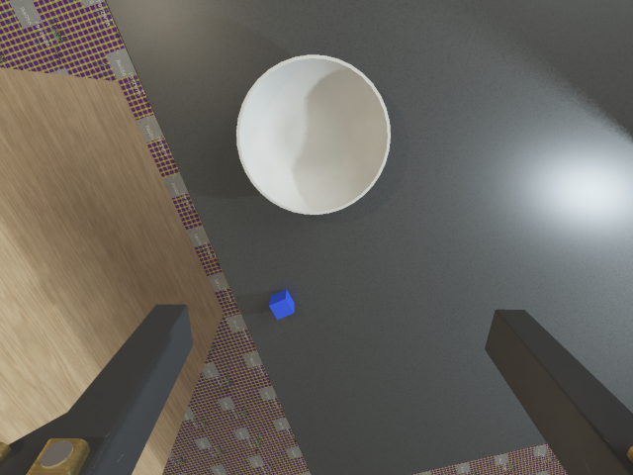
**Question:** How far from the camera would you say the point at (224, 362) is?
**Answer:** 55.6in

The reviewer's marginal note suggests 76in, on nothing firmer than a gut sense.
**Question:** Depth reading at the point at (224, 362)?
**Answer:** 55.6in

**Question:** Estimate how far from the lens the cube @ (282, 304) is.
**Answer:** 17.1in

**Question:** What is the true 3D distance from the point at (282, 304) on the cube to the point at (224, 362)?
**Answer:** 44.1in

